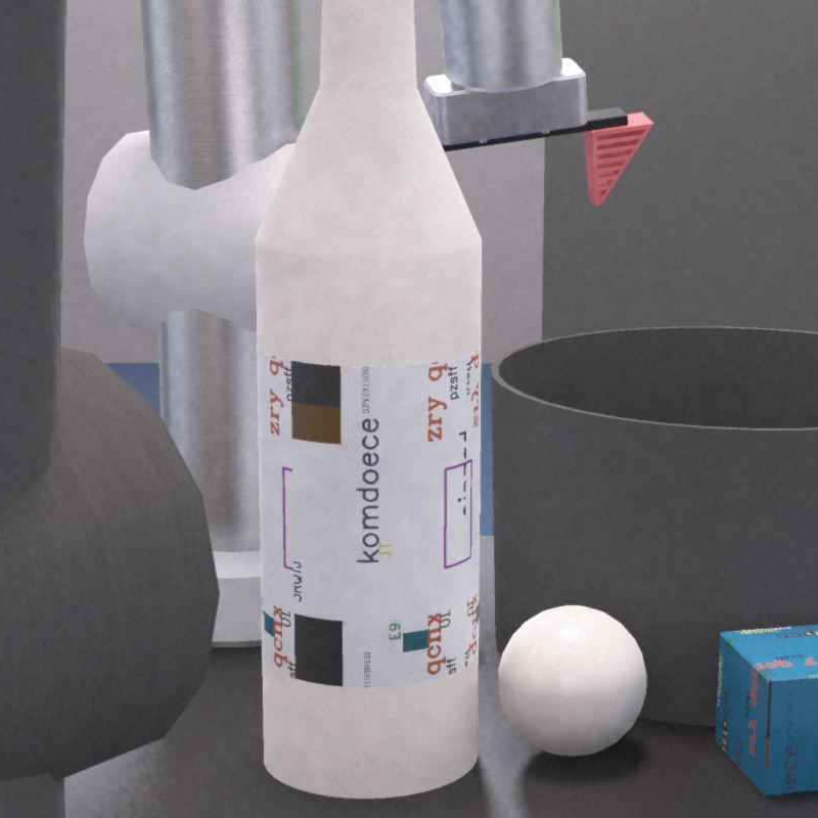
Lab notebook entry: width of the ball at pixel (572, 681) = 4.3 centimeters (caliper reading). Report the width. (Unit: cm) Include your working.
Real size = 4.3 cm (as stated)
No estimate is needed, so the answer is 4.3 cm.
